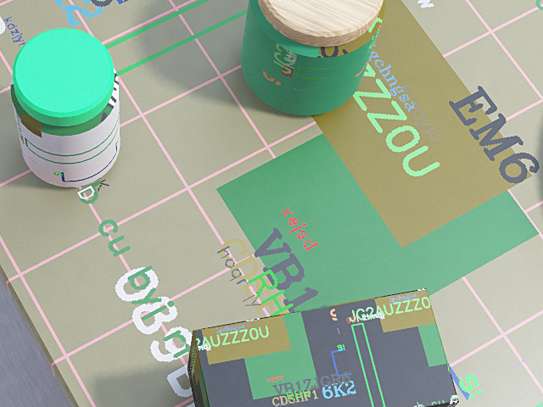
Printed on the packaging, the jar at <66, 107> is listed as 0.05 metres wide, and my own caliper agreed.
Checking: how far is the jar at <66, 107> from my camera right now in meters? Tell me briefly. The camera is 0.58 metres from the jar at <66, 107>.
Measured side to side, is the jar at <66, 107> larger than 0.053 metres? no
